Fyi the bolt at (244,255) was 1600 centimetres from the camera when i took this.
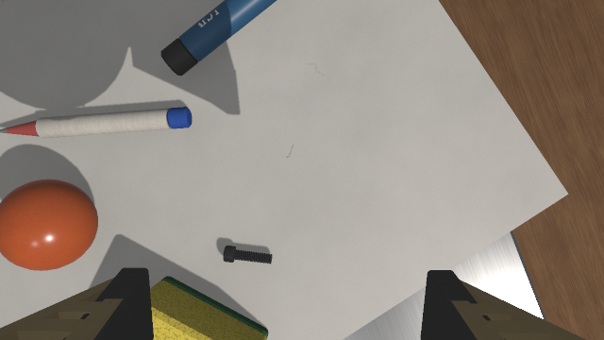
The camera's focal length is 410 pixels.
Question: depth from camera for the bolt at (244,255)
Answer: Roughly 19.3 centimetres. The 1600 centimetres figure must have the wrong number or unit.

